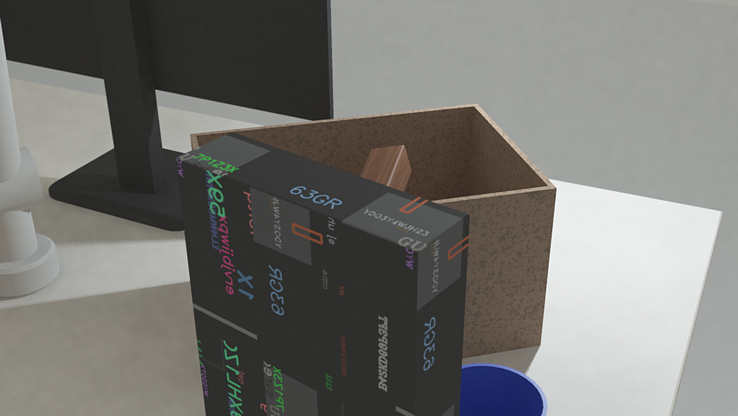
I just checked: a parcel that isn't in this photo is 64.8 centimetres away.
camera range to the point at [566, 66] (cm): 402.7
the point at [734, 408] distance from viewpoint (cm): 207.5
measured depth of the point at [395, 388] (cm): 57
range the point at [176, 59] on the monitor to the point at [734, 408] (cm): 157.7
